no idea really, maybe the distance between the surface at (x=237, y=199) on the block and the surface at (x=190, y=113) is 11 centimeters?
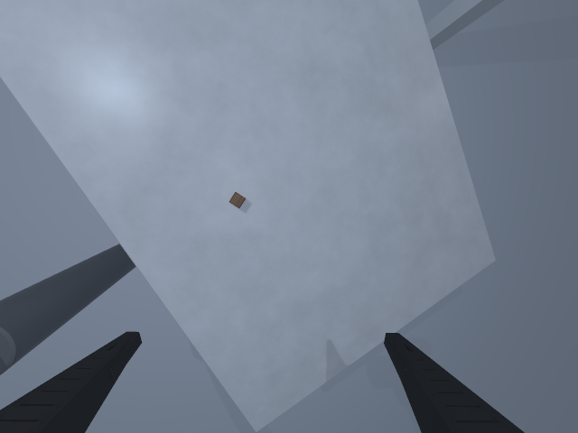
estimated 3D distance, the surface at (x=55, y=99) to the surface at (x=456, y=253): 75.2 centimeters
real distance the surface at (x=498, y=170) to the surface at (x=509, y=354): 157.5 centimeters
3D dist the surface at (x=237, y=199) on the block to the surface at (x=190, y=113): 14.8 centimeters
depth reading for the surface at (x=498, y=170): 165.4 centimeters
